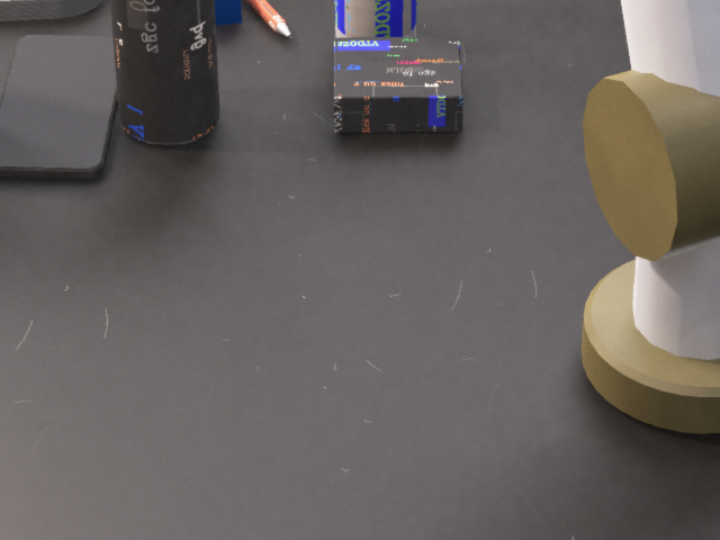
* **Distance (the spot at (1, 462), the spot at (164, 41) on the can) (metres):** 0.32
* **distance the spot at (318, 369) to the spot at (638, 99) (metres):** 0.27
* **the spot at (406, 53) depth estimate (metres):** 1.74
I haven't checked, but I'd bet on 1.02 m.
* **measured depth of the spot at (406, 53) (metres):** 1.74
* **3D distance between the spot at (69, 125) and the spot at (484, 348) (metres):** 0.34
